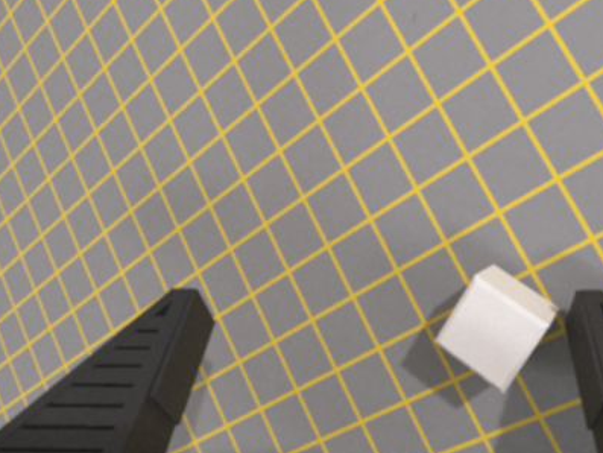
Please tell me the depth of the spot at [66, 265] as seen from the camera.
22.5 cm
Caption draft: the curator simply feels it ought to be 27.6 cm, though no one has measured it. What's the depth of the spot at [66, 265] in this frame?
22.5 cm
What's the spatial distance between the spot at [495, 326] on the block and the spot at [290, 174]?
8 cm
